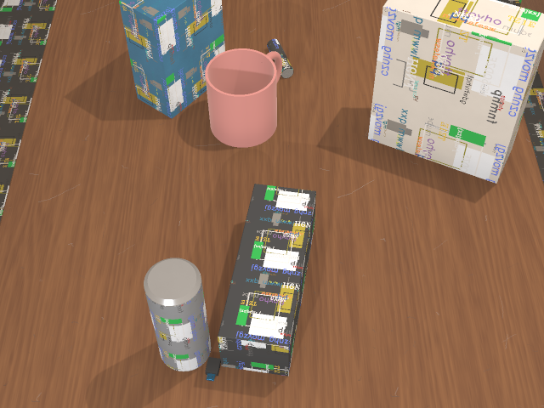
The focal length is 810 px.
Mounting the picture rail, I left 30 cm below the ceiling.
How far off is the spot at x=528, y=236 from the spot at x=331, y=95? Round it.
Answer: 32 cm
